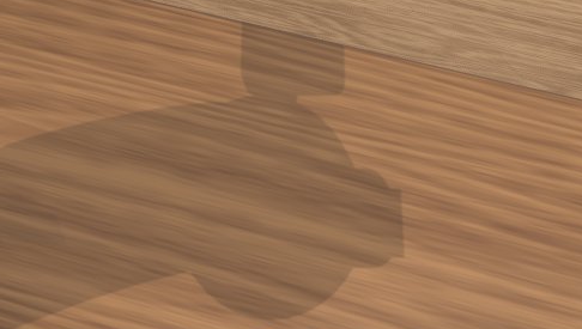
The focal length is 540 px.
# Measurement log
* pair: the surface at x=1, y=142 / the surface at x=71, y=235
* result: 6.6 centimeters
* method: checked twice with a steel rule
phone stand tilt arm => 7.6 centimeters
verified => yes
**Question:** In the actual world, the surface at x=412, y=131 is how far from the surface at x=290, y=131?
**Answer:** 6.4 centimeters

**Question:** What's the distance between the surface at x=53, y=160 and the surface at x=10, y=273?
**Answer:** 6 centimeters

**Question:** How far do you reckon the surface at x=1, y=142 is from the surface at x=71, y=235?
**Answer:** 6.6 centimeters

